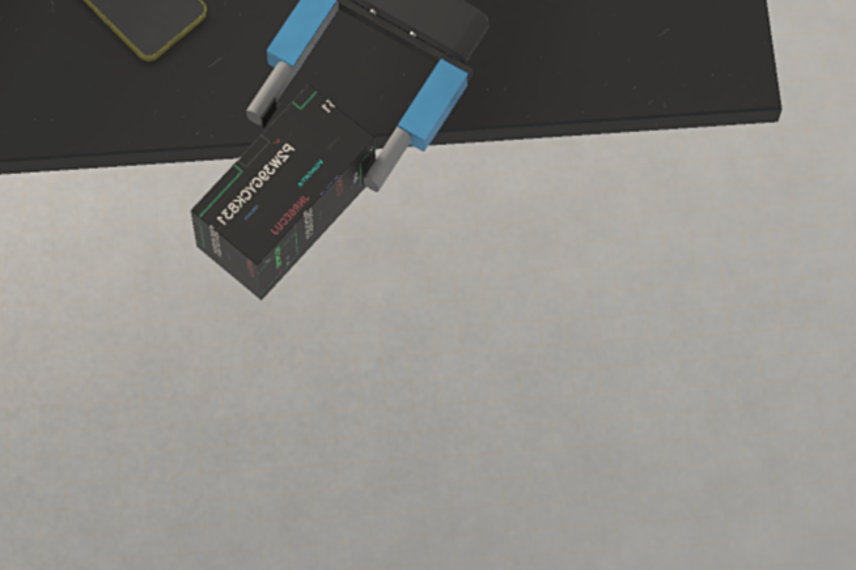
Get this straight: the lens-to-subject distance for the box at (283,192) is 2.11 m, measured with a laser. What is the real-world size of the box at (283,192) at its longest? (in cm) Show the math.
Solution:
Depth ~ 211.0 cm (your figure)
Opposite edges: (218, 263), (350, 119)
Size in the image = sqrt((350 - 218)**2 + (263 - 119)**2) = 195 px
Focal length ~ 3460 px
Actual size = depth * size in the image / focal length = 211.0 * 195 / 3460 = 11.9 cm
